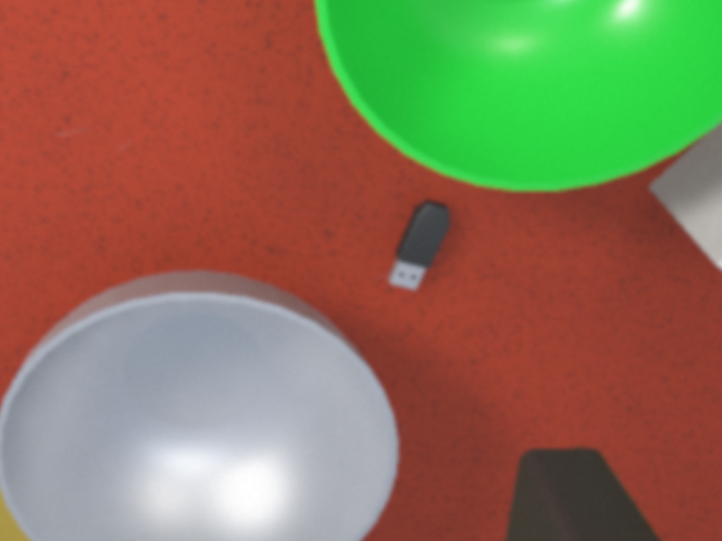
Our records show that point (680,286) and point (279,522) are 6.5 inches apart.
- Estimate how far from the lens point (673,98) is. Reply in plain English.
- The distance from the camera to point (673,98) is 12.1 inches.
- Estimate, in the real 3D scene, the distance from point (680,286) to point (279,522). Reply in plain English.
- From point (680,286) to point (279,522) it is 6.5 inches.
